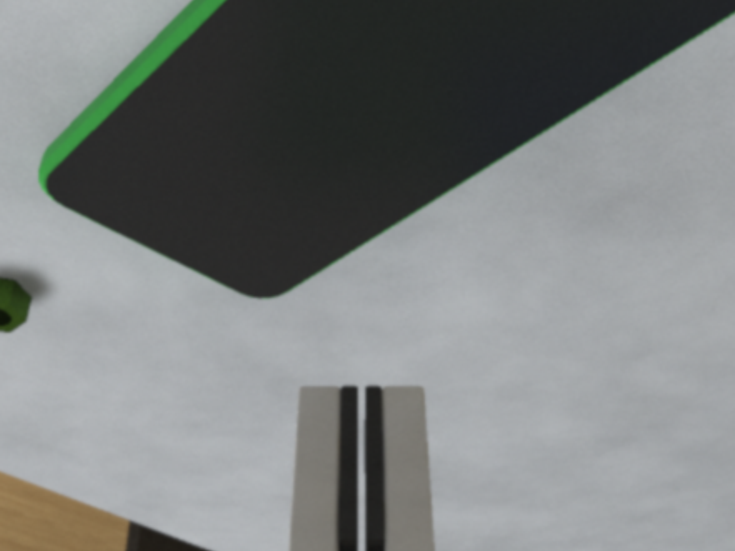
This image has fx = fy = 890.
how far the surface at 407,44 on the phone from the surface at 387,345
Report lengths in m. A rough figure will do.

0.13

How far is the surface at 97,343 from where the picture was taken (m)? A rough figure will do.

0.28

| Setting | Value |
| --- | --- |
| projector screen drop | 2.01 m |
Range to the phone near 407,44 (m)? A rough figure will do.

0.17

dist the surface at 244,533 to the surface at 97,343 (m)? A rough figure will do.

0.18

